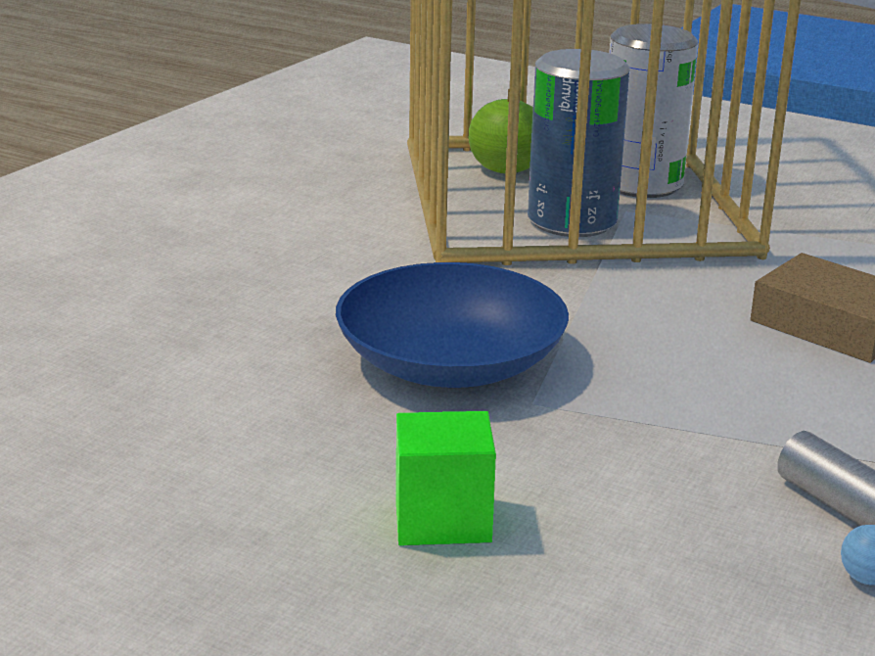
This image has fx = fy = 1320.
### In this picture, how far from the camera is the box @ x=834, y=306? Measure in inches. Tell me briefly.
Approximately 31 inches.

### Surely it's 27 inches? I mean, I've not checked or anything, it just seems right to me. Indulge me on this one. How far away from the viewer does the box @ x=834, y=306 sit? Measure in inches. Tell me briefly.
Estimated at 31 inches.

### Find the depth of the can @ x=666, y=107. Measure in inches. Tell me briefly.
Looks like 38.9 inches.

